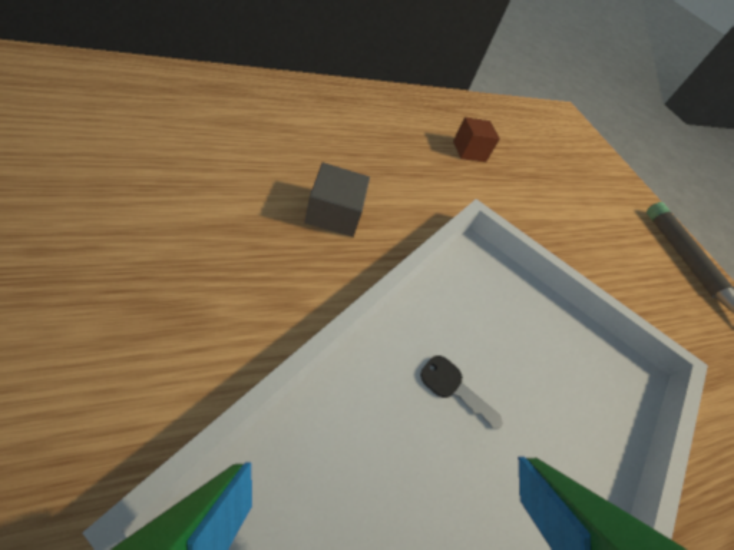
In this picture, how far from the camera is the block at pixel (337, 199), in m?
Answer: ~0.23 meters
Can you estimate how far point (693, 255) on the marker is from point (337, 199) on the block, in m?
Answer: ~0.28 meters
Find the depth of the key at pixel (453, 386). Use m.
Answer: ~0.2 meters
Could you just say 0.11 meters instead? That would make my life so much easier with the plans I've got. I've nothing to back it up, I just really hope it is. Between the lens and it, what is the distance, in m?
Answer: ~0.2 meters
